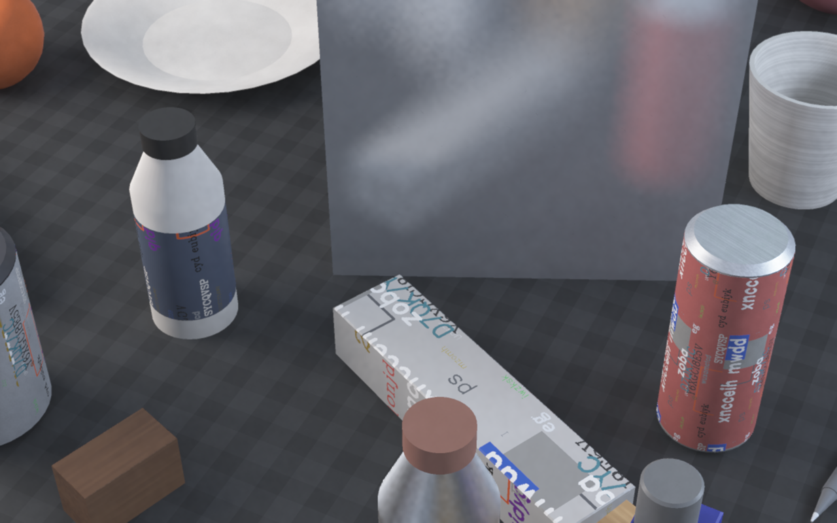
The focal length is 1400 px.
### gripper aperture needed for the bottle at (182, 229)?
2 inches

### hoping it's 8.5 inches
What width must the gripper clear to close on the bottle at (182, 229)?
2 inches

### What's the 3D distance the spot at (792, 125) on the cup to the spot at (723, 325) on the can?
8.6 inches

